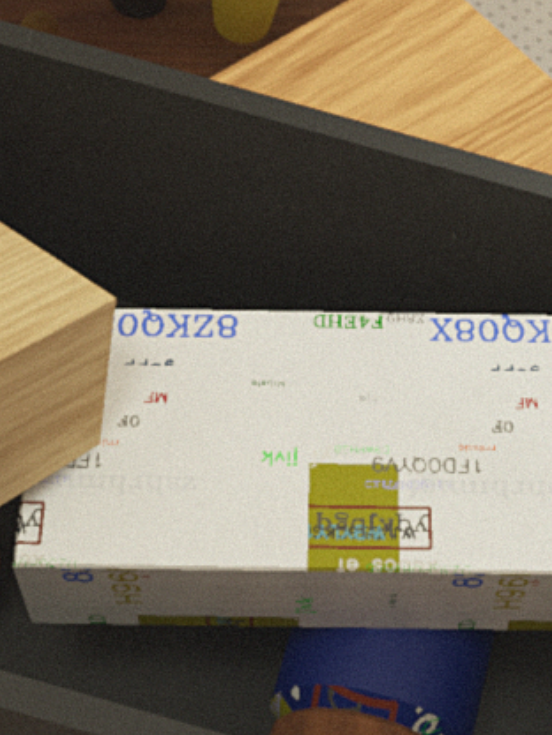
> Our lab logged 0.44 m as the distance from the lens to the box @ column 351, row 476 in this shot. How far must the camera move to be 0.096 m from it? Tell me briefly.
It works out to 0.344 m.
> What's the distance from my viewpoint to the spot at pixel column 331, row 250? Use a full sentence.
The scene depth at the spot at pixel column 331, row 250 is 0.518 m.
